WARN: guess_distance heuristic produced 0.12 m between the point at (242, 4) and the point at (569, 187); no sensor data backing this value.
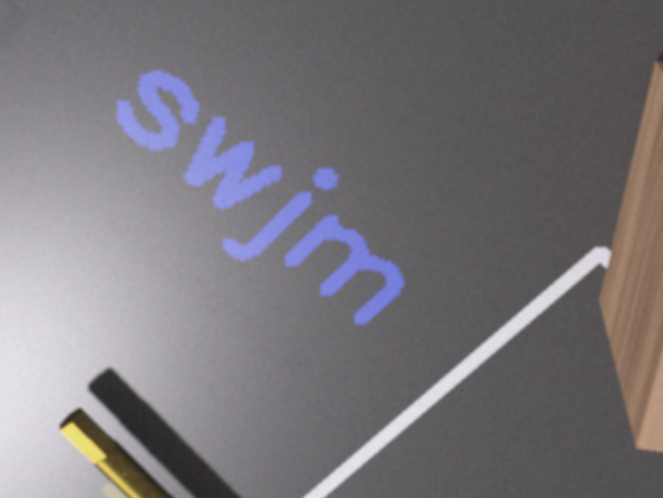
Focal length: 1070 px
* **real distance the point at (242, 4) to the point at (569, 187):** 0.07 m.
